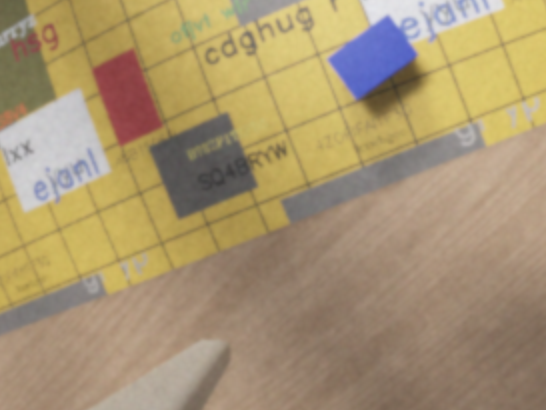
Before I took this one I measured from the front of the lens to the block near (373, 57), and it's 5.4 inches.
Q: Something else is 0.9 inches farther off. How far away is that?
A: 6.3 inches
